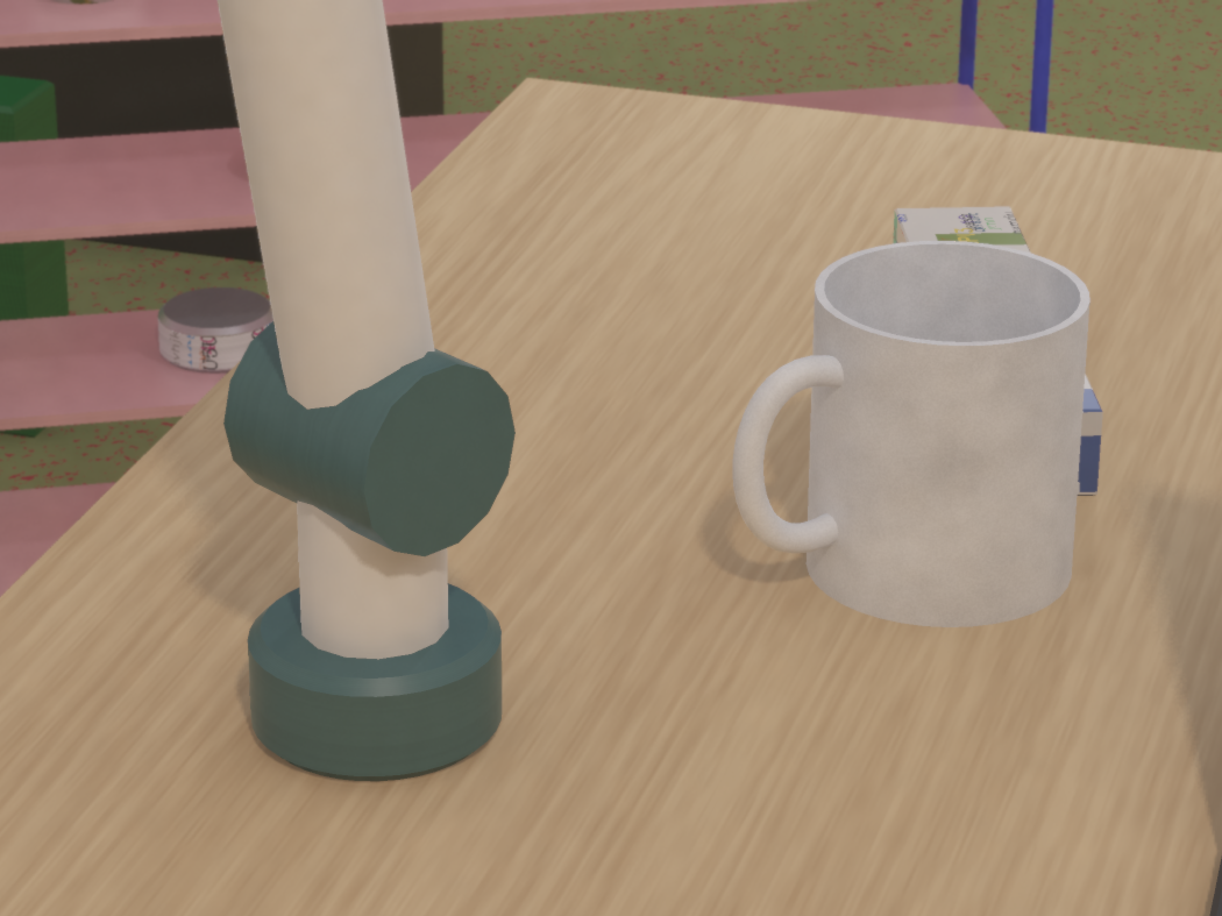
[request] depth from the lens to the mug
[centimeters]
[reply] 112.9
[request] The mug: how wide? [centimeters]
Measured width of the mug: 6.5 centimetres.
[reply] 6.5
